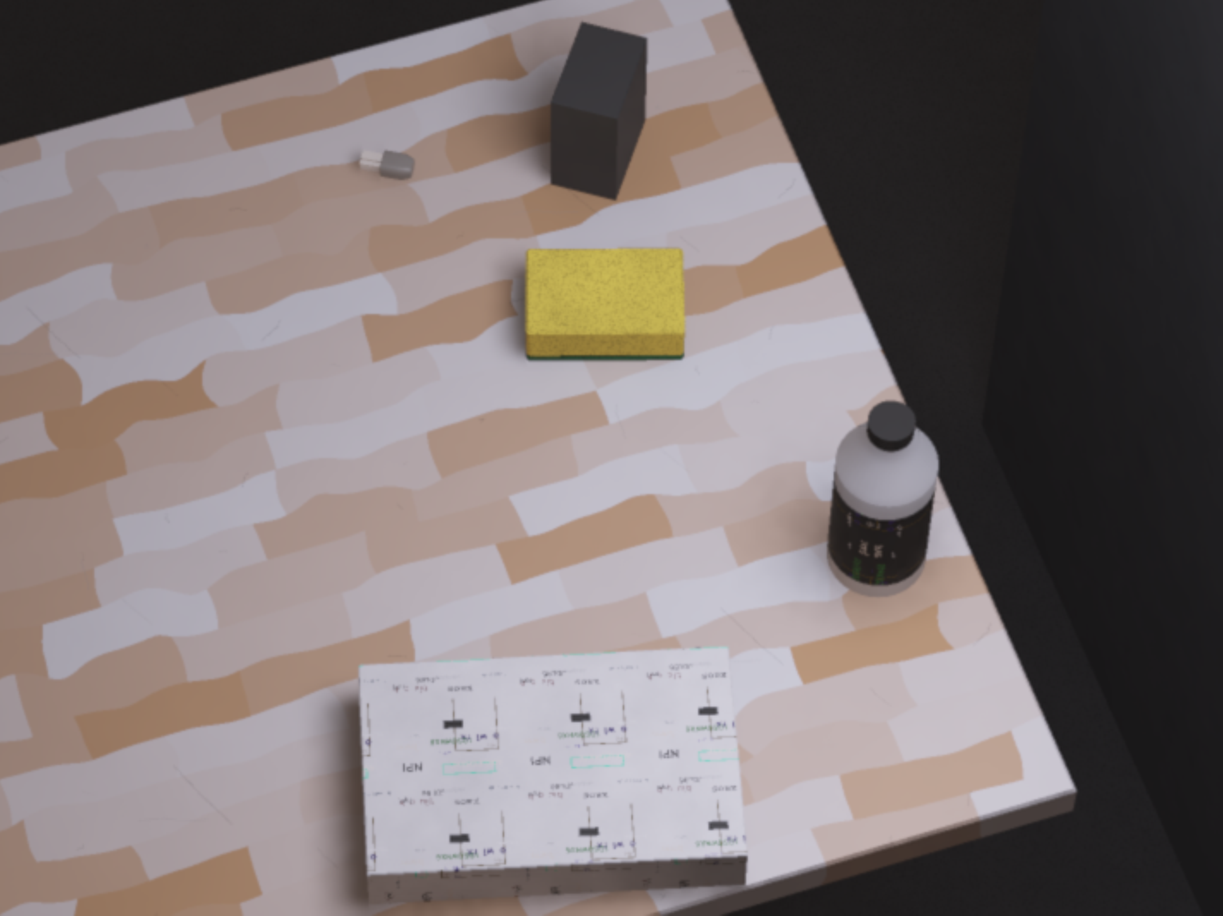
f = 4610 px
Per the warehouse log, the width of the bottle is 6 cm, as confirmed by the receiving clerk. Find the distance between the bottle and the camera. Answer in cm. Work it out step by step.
Physical size = 6.0 cm (your figure)
Endpoints: (833, 493), (932, 504)
Size in the image = sqrt((932 - 833)^2 + (504 - 493)^2) = 100 px
Distance = focal length * physical size / size in the image = 4610 * 6.0 / 100 = 276.6 cm
